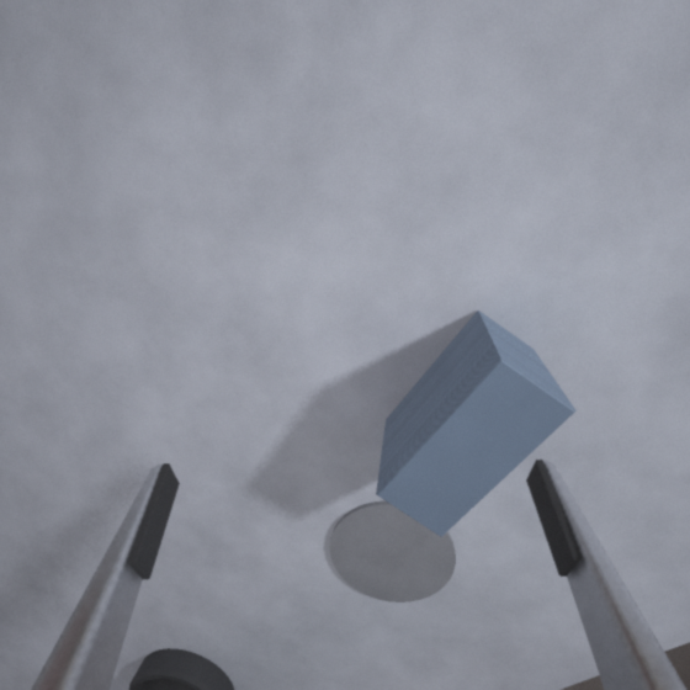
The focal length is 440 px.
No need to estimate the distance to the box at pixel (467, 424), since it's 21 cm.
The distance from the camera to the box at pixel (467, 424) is 21 cm.
